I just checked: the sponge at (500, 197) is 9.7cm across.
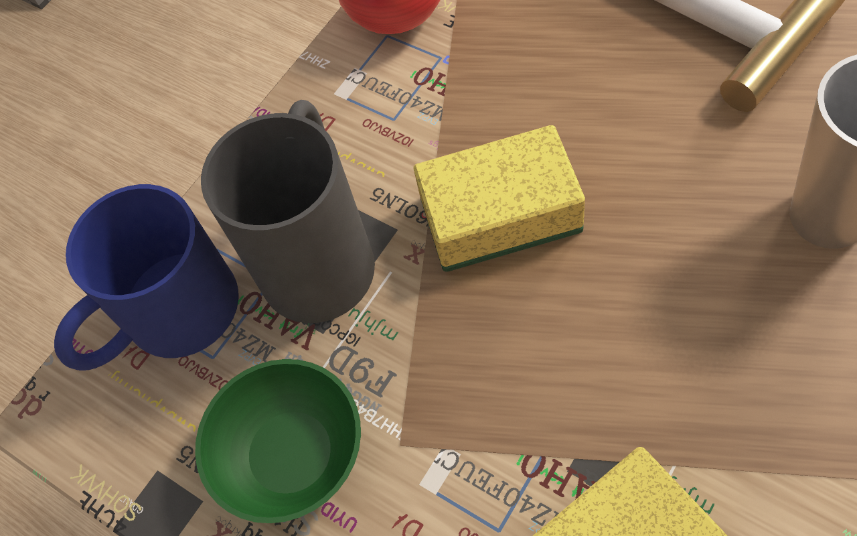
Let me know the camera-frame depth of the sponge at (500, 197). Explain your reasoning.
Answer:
Actual size ≈ 9.7 cm (from the question)
Edge pixels: (427, 219), (575, 175)
Size in the image = √((575 − 427)² + (219 − 175)²) = 154 px
Focal length ≈ 930 px
Depth = focal length × actual size ÷ size in the image = 930 × 9.7 ÷ 154 = 58.6 cm
